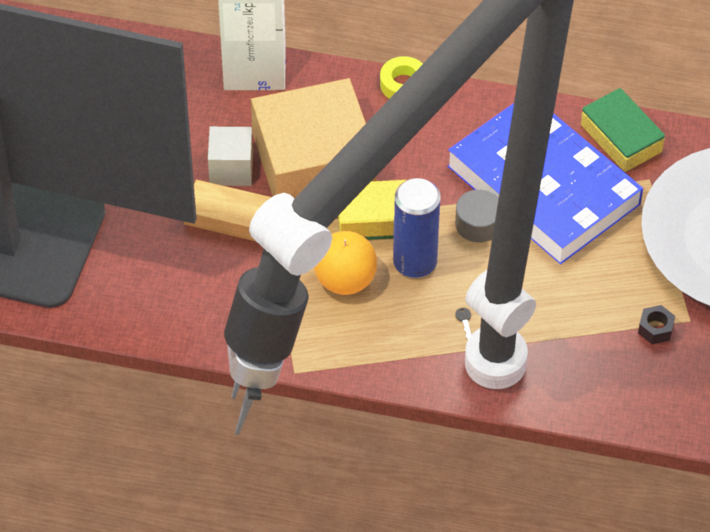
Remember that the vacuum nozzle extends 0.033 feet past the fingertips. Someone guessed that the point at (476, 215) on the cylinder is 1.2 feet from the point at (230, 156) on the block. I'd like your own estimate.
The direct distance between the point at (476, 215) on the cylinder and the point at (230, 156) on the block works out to 1 foot.
